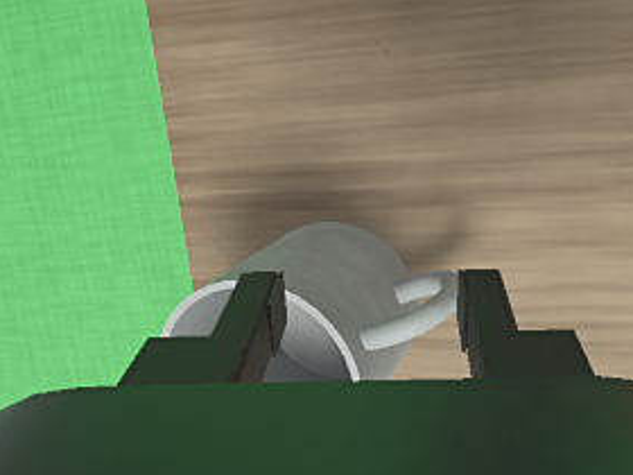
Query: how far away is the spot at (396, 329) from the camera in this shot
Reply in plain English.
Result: 8.8 inches from the camera.
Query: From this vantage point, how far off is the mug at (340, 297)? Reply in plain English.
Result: Its depth is about 9.4 inches.
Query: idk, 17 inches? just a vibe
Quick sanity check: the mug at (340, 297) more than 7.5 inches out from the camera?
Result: Yes.
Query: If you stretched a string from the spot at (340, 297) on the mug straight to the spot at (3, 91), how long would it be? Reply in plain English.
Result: About 9.1 inches.
